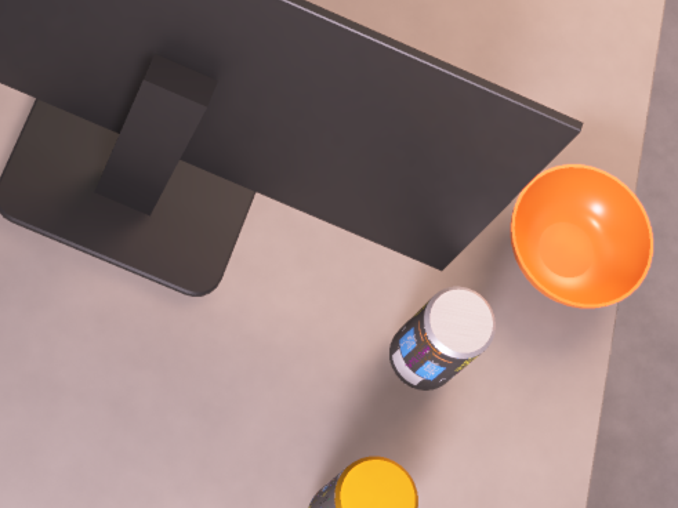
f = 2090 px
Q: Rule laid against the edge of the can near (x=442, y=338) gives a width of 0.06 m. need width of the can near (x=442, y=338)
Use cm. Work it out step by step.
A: True size = 6.0 cm, as given
There's nothing to calculate: the width is 6.0 cm.
